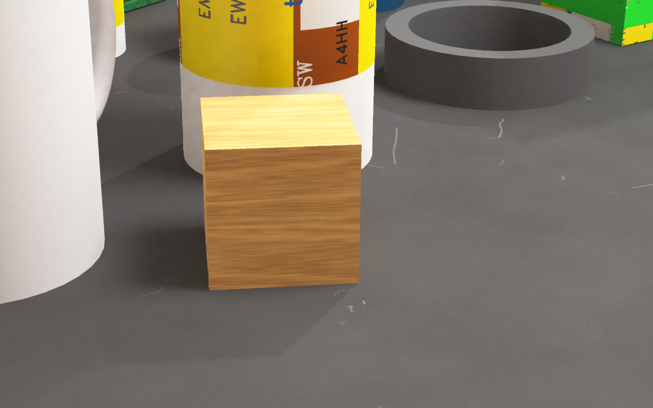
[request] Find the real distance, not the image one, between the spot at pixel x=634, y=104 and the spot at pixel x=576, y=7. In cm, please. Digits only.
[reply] 11.6
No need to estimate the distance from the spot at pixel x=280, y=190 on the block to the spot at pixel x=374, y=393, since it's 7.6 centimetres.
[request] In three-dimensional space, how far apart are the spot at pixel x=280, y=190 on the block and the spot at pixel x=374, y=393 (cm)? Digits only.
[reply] 7.6
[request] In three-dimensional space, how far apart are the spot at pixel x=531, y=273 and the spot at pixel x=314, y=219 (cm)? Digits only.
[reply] 7.6
